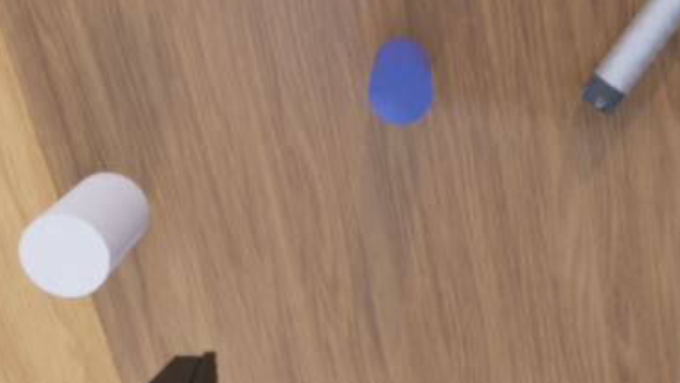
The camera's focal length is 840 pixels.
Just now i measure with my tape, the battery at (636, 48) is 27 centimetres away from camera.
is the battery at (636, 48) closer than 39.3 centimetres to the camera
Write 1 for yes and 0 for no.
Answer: 1
